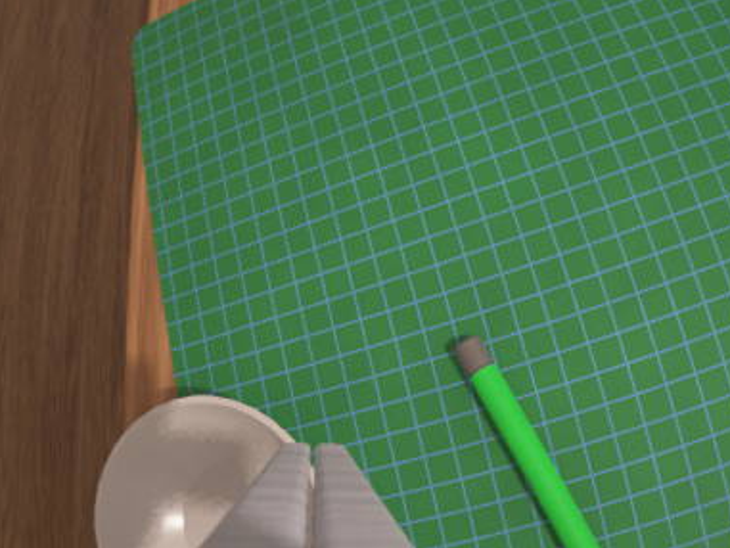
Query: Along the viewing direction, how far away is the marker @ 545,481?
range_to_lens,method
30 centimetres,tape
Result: 30 centimetres
